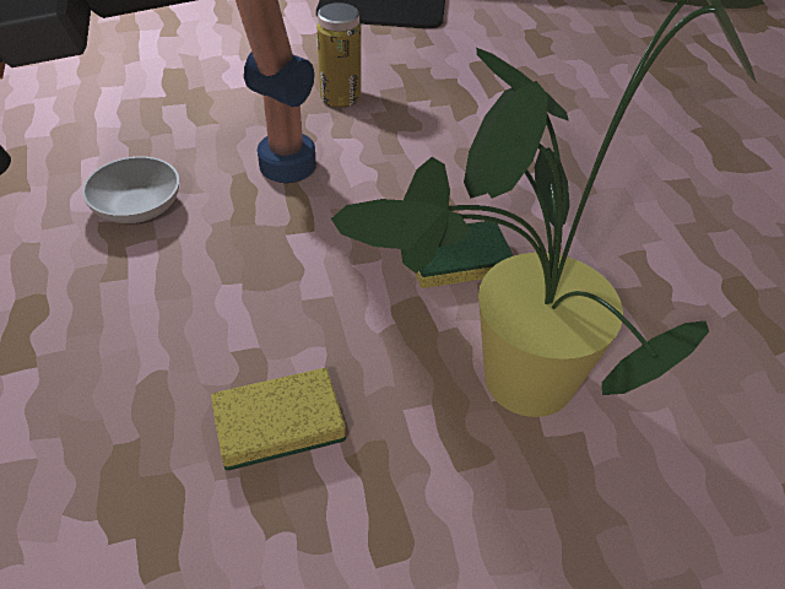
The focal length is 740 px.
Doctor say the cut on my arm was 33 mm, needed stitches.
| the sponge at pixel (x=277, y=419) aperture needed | 76 mm. |
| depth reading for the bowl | 936 mm. |
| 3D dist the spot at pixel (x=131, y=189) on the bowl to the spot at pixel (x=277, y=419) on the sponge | 419 mm. |
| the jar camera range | 1014 mm. |
